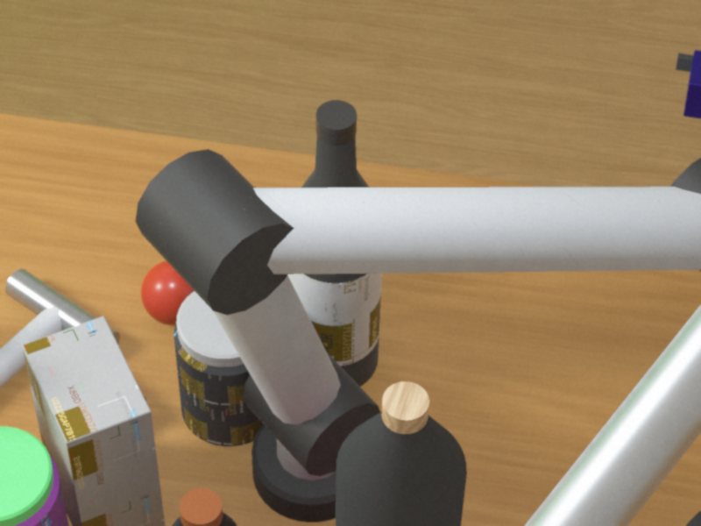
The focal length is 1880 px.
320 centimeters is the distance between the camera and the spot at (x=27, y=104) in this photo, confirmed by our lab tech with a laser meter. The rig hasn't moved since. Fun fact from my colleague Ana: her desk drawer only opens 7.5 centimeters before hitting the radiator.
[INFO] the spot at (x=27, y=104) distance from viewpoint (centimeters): 320
